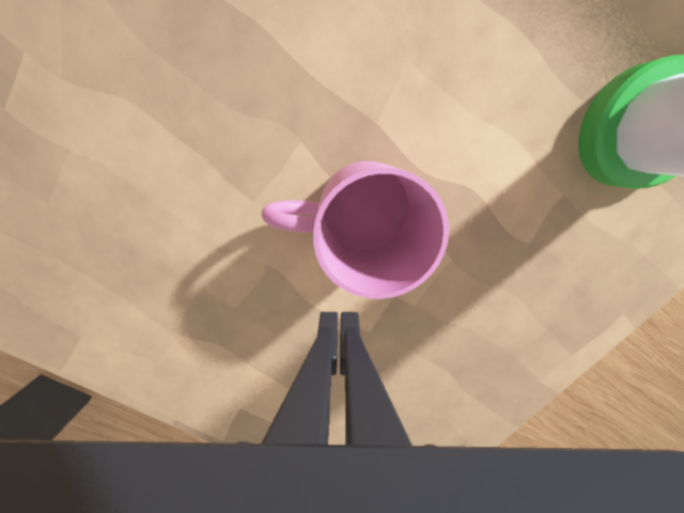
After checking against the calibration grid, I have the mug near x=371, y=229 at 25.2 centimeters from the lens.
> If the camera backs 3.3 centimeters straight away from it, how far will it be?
28.5 centimeters
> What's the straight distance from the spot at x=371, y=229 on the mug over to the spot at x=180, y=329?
around 20.5 centimeters
